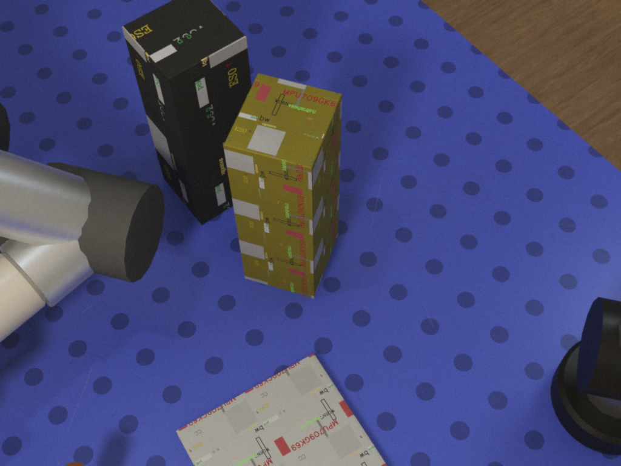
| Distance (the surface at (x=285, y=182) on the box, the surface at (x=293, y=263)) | 4.9 in |
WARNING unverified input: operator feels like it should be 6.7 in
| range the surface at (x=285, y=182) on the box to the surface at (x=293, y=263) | 4.9 in |
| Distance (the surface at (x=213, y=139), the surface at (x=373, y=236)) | 7.4 in |
